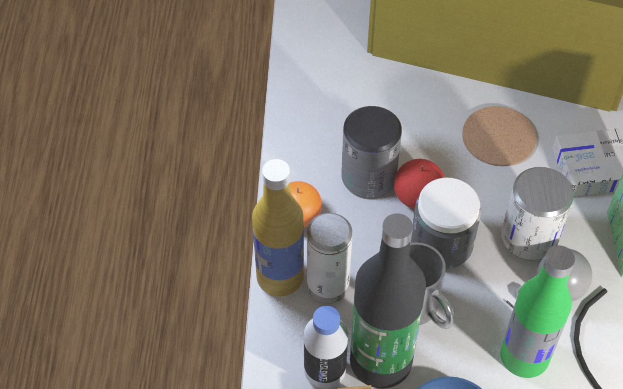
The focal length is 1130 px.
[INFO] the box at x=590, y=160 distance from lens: 1501 mm
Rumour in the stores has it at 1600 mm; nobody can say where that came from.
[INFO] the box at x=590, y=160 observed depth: 1501 mm
